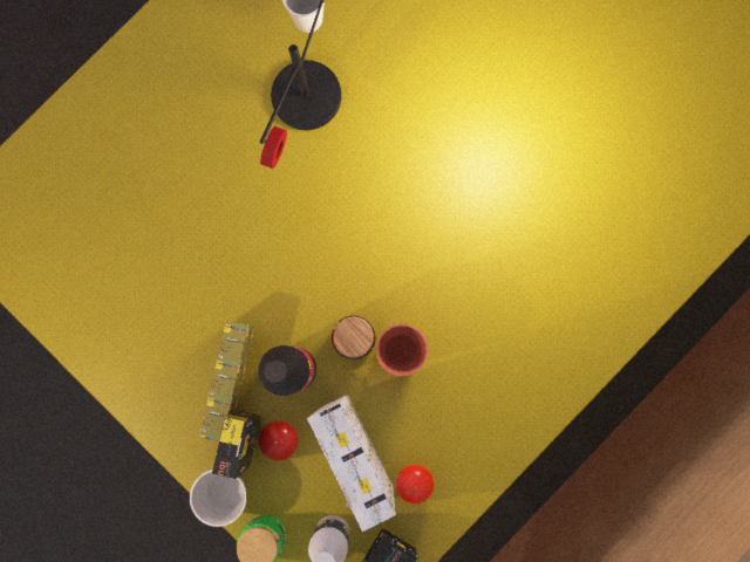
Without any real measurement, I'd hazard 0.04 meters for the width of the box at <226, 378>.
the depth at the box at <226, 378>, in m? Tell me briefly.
1.54 meters.
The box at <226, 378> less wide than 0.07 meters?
yes
